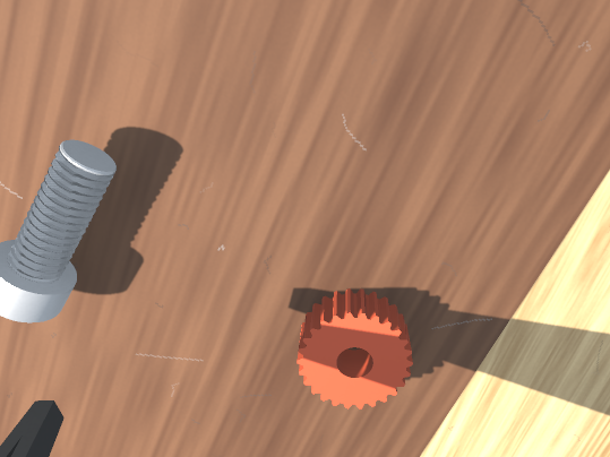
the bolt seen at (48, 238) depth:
12 cm
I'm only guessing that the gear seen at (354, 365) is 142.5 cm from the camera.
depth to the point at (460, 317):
13.7 cm
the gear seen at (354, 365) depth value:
13.6 cm
